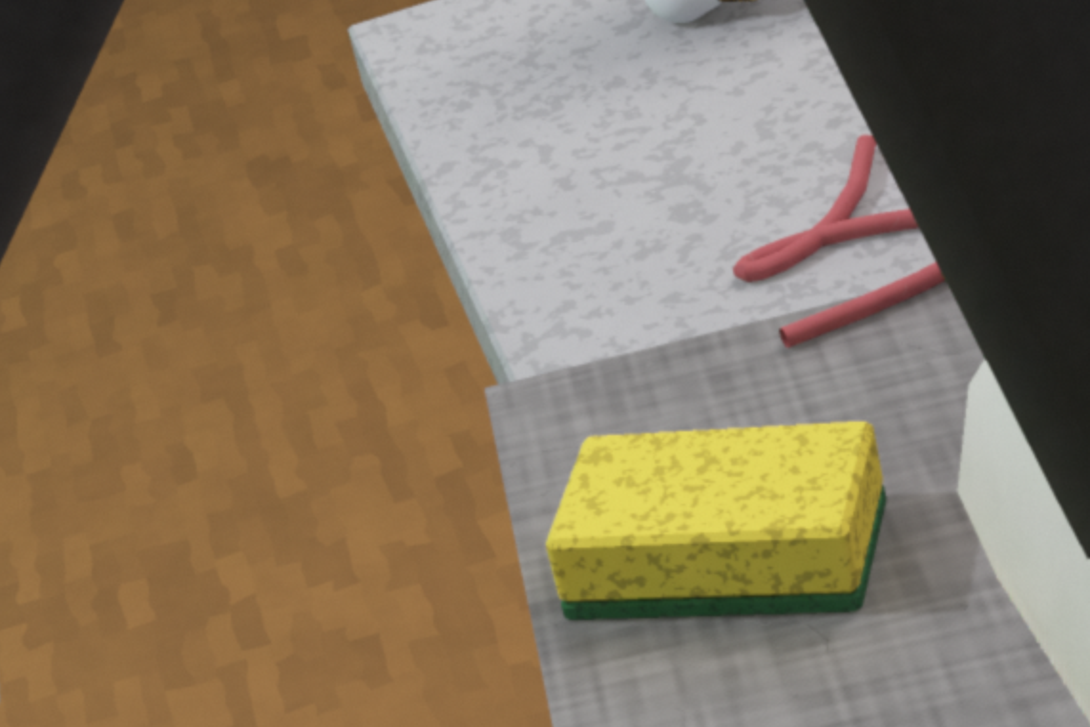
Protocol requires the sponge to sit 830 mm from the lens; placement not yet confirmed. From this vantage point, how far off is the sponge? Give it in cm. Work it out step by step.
Physical span ≈ 9.3 cm
Opposite edges: (551, 527), (883, 515)
Apparent span = √((883 - 551)² + (527 - 515)²) = 332 px
Focal length ≈ 2980 px
Depth = focal length · physical span / apparent span = 2980 · 9.3 / 332 = 83.5 cm
